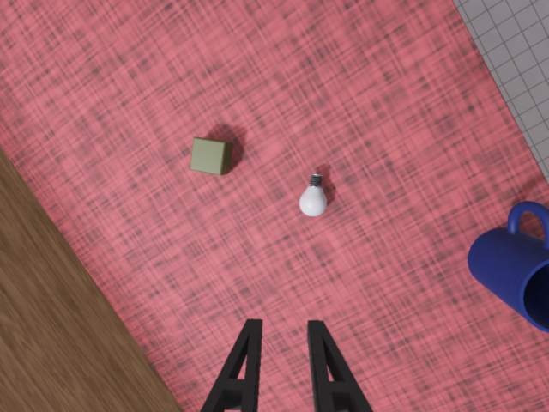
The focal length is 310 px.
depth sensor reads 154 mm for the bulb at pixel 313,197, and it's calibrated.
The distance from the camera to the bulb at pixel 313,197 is 154 mm.
